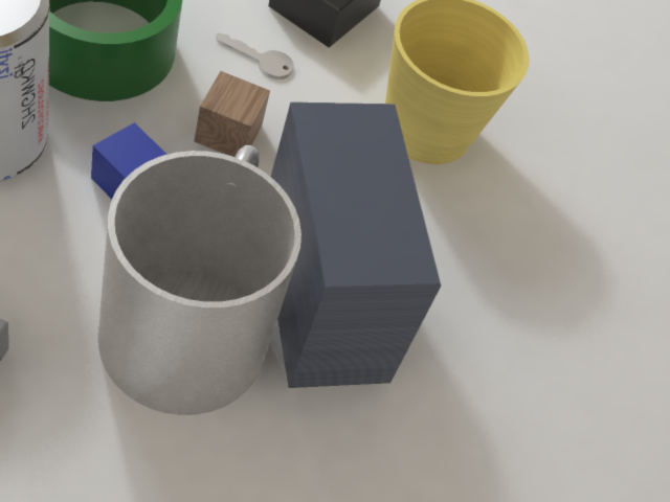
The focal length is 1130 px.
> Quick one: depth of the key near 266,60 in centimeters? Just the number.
71.7
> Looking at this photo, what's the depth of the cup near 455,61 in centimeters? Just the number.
70.7
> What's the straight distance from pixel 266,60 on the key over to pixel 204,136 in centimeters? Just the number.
8.3
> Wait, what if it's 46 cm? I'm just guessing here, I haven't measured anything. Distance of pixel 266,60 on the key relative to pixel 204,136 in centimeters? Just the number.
8.3
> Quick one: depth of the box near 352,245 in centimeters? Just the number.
52.9
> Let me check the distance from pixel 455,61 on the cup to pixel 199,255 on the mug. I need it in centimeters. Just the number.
21.9
